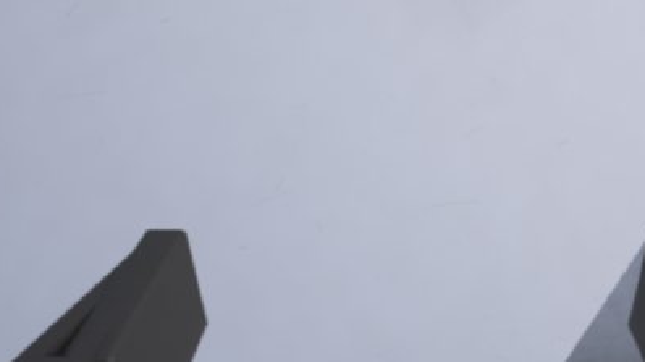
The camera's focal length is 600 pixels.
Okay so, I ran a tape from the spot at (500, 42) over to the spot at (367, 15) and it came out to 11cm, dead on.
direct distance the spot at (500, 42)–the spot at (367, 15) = 11cm
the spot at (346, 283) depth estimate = 63.9cm
